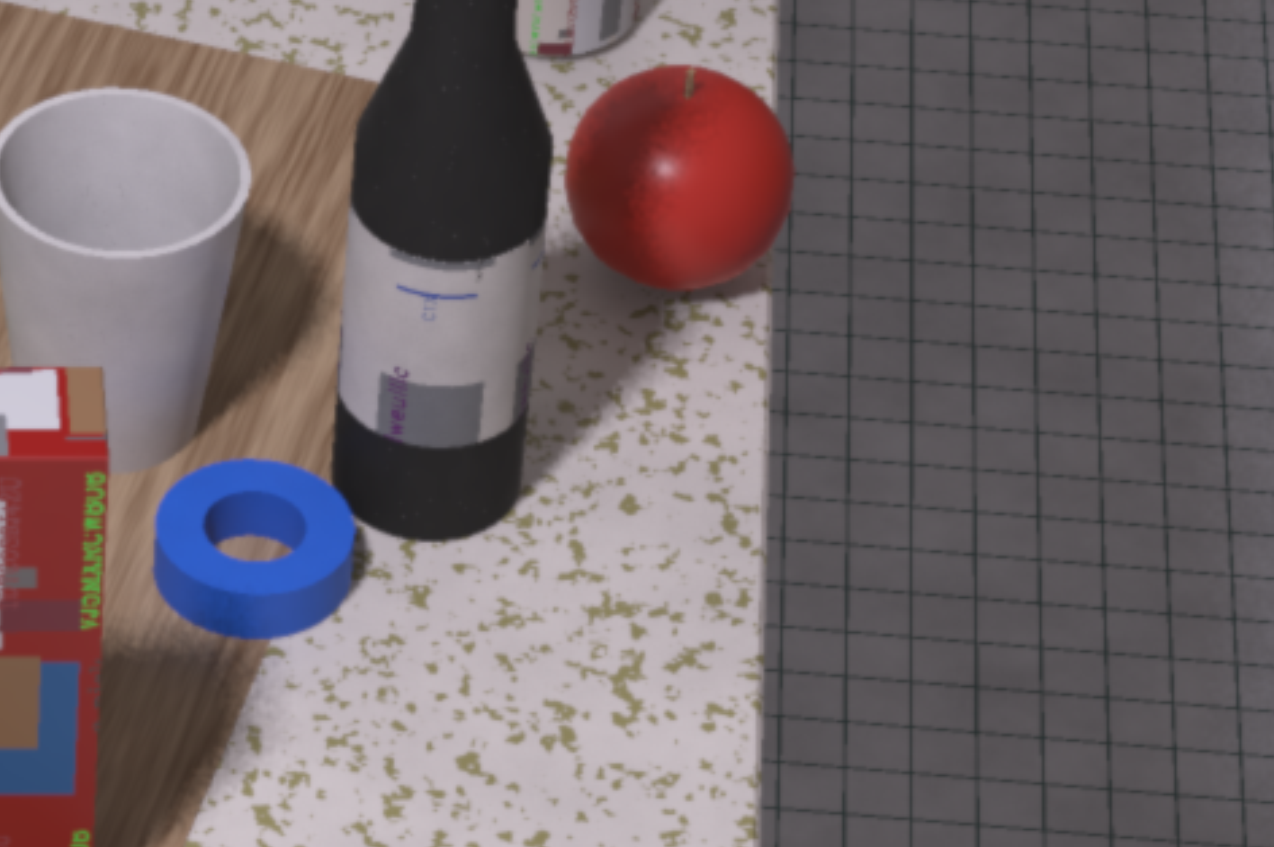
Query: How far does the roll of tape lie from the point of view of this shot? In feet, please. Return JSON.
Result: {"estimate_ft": 7}
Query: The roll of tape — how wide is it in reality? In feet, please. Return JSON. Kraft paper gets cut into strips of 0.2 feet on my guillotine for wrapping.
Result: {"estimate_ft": 0.2}
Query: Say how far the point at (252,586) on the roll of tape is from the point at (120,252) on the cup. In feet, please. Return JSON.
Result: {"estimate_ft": 0.4}
